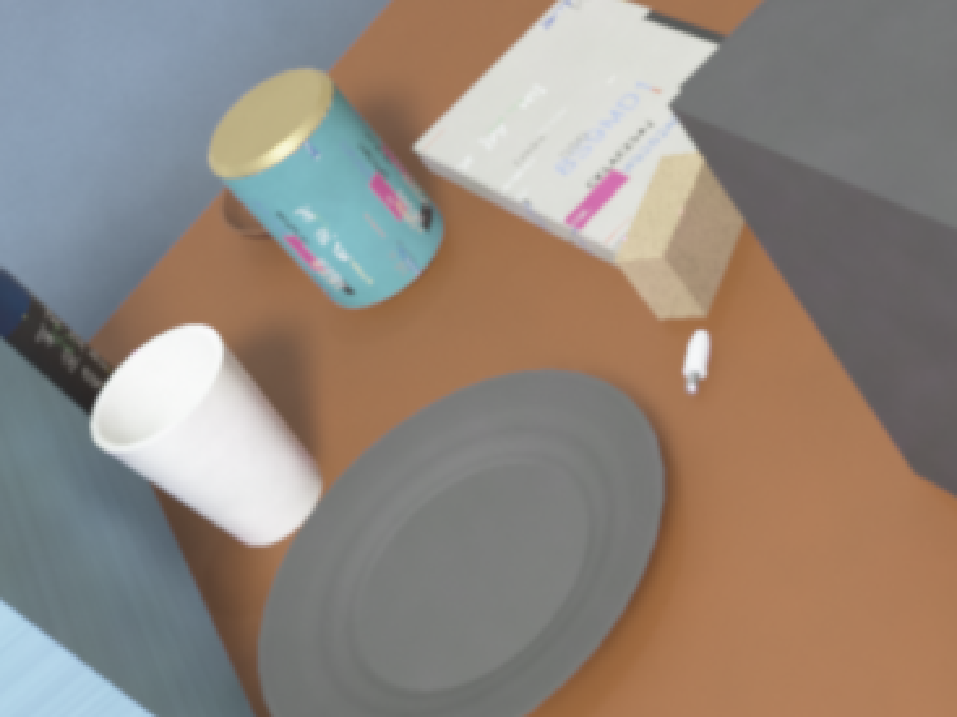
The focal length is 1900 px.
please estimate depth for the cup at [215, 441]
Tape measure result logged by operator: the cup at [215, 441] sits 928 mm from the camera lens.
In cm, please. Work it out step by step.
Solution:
Depth ~ 92.8 cm (given)
Answer: 92.8 cm
